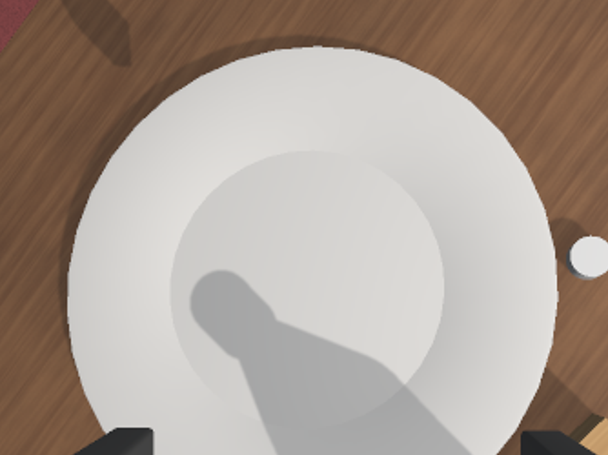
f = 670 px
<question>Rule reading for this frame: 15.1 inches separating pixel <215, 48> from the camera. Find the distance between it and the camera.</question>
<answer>15.1 inches</answer>
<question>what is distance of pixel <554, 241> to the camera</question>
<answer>around 12.9 inches</answer>
